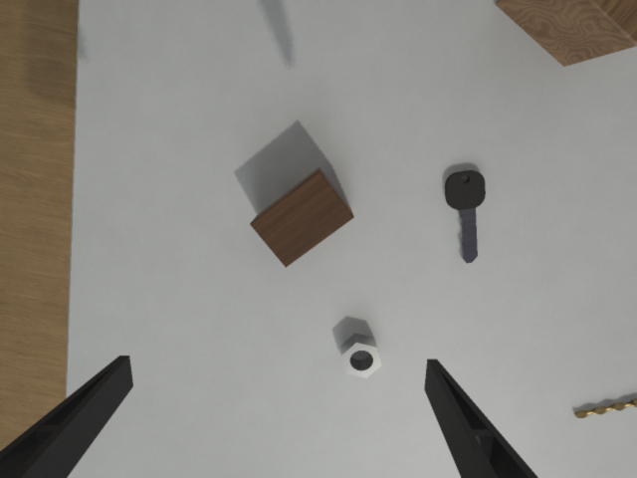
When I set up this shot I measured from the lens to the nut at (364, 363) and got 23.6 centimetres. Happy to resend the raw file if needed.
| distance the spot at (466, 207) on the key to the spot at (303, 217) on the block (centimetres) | 9.2 |
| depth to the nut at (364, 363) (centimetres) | 23.6 |
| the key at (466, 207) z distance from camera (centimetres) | 21.1 |
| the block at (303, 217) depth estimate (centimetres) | 19.3 |
